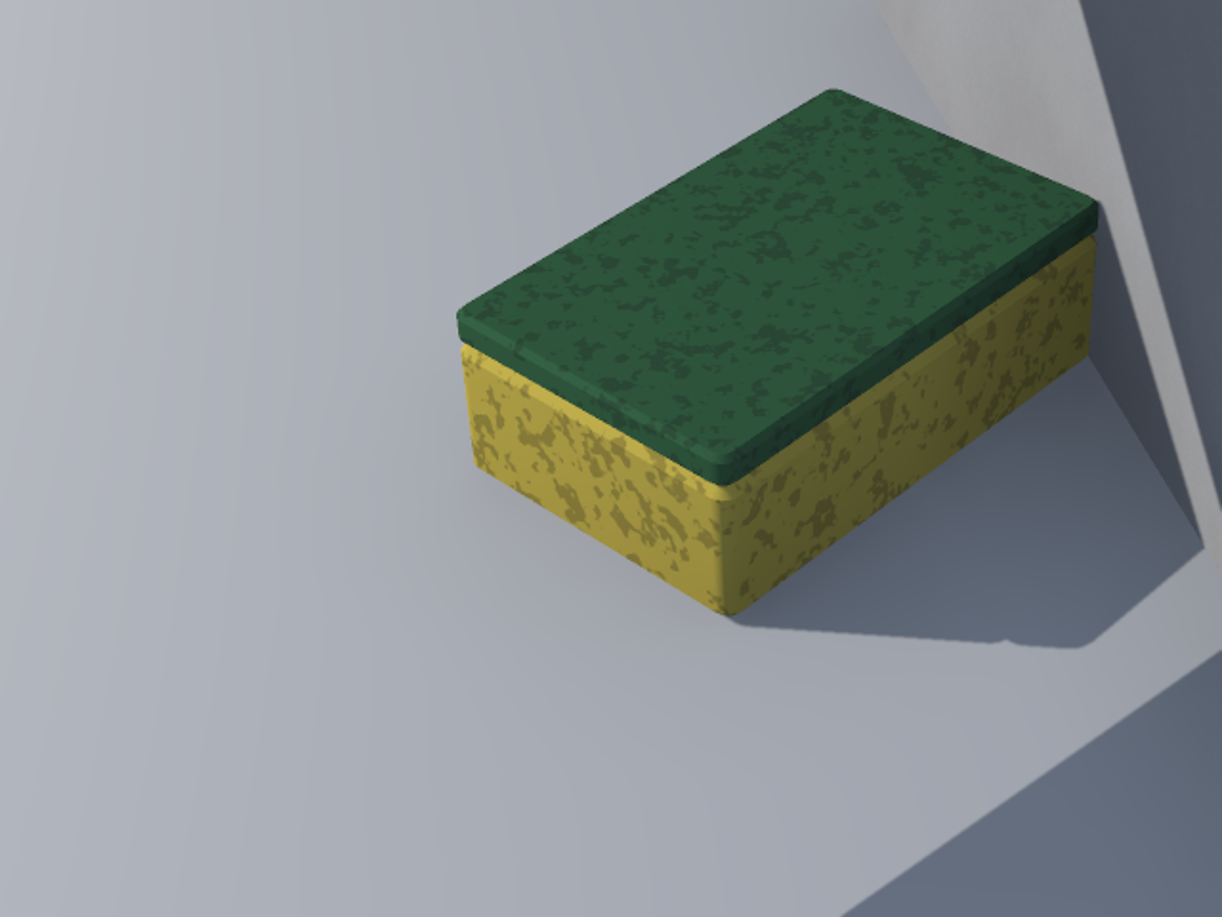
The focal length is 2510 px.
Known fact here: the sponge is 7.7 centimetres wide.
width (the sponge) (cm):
7.7
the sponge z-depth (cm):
44.8
